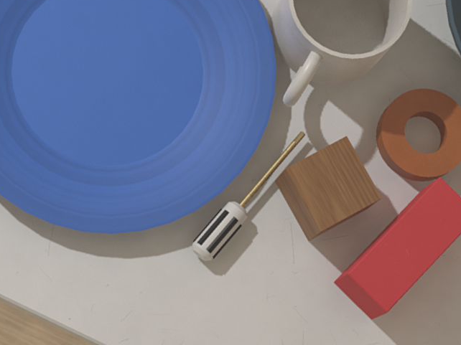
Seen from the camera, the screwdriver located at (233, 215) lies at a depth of 117.8 cm.
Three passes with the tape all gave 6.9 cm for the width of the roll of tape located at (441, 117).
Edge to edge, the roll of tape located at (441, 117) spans 6.9 cm.
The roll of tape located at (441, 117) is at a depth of 120.4 cm.
